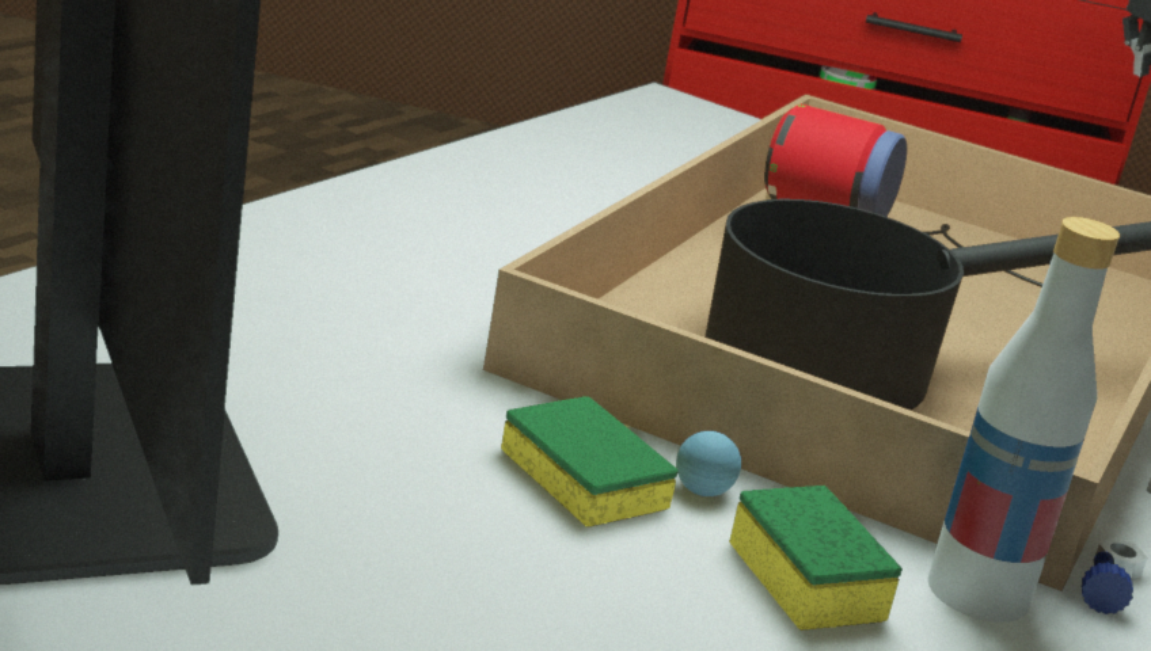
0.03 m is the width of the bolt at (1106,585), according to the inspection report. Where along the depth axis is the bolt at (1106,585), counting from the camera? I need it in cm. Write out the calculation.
Real span ≈ 3.0 cm (given)
Edges: (1087, 602), (1124, 569)
Apparent span = √((1124 − 1087)² + (602 − 569)²) = 50 px
Focal length ≈ 1720 px
Distance from the camera = focal length × real span / apparent span = 1720 × 3.0 / 50 = 103.2 cm
